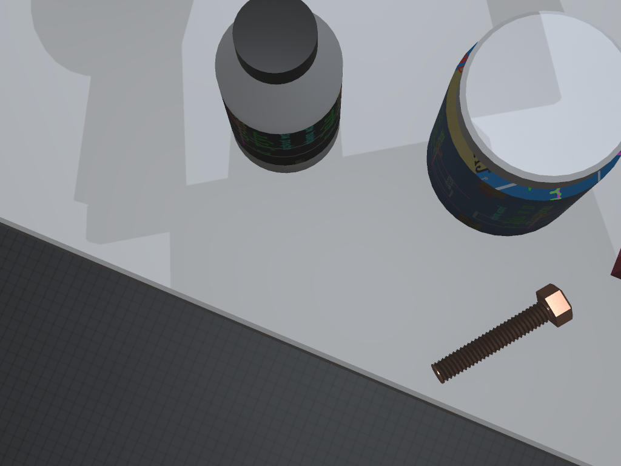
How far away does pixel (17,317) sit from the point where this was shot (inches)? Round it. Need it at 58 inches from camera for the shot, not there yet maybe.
46 inches
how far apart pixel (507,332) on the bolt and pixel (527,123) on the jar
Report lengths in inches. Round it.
4 inches
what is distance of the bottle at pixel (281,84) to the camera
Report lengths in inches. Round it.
15 inches
